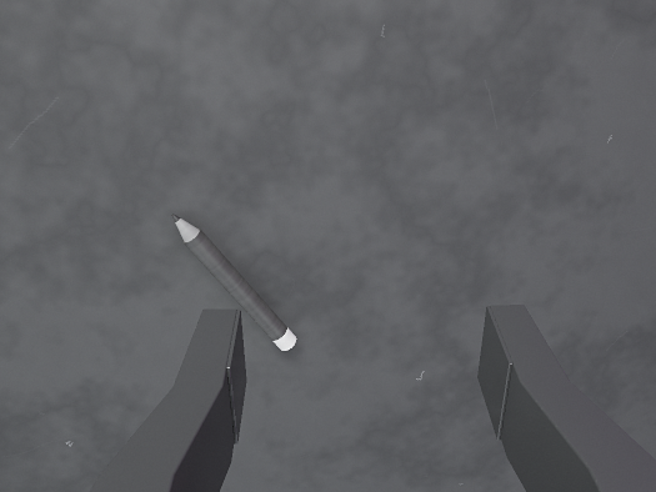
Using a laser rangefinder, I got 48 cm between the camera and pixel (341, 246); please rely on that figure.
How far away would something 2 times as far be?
96 cm
